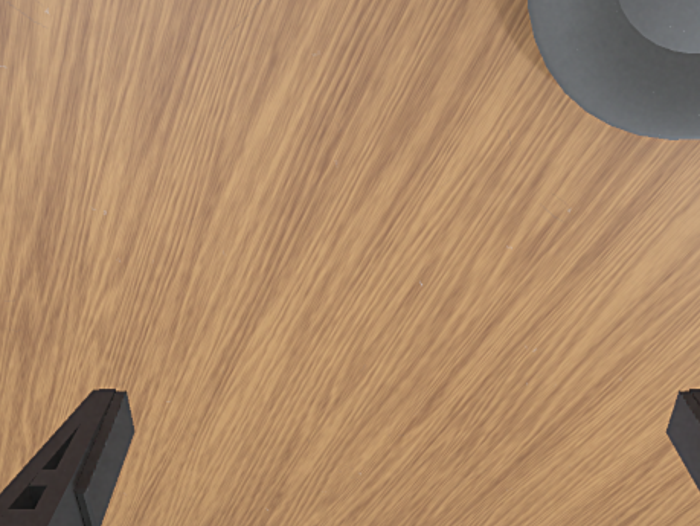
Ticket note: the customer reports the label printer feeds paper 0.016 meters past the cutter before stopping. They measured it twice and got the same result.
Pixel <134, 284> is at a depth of 0.441 meters.
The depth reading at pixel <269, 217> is 0.407 meters.
